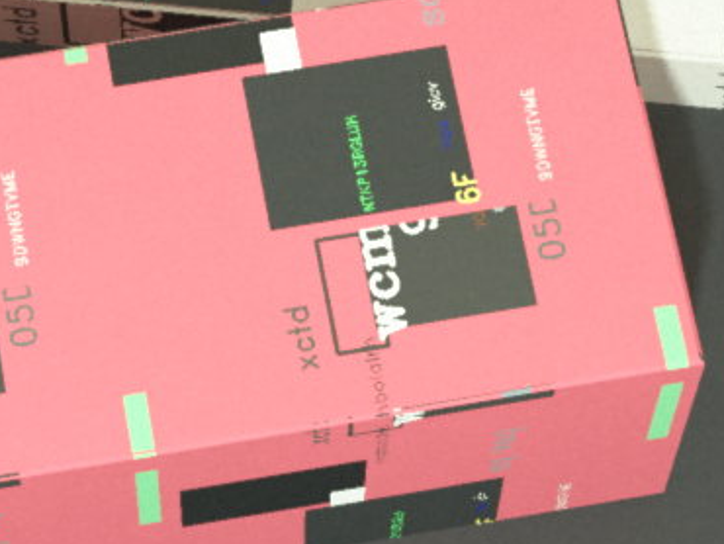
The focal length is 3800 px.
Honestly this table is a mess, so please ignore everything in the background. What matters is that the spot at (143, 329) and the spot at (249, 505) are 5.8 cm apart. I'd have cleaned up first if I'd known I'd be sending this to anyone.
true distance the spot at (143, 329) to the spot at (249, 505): 5.8 cm
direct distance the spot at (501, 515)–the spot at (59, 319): 13.4 cm
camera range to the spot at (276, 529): 87.2 cm
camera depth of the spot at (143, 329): 81.5 cm
